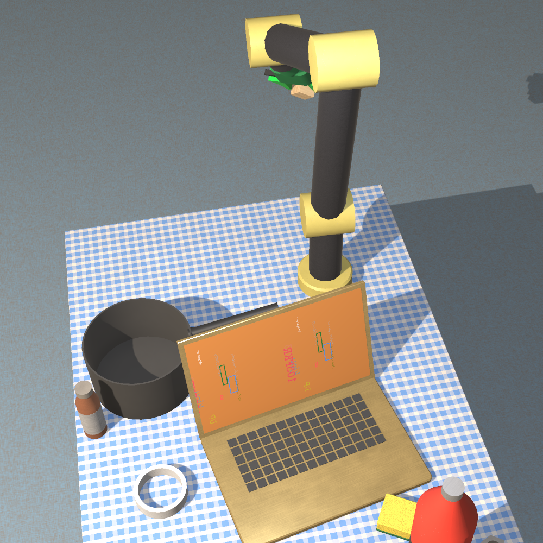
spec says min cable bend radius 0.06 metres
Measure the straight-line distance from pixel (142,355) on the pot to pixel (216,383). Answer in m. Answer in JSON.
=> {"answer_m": 0.24}
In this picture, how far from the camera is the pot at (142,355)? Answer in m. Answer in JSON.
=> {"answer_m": 1.8}
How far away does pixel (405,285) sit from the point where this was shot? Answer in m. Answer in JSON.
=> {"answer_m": 1.91}
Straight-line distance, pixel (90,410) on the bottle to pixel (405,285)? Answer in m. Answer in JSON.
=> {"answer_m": 0.7}
